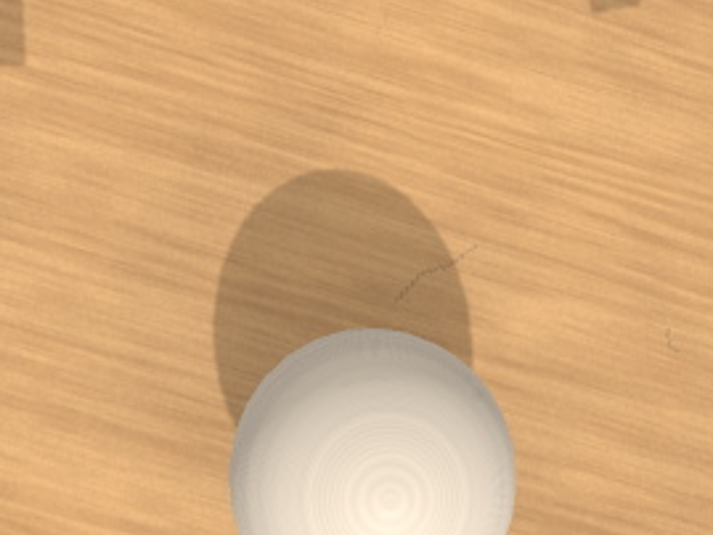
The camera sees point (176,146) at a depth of 183 millimetres.
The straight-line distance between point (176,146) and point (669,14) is 85 millimetres.
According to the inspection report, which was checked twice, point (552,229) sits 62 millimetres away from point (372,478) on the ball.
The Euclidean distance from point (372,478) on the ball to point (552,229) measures 62 millimetres.
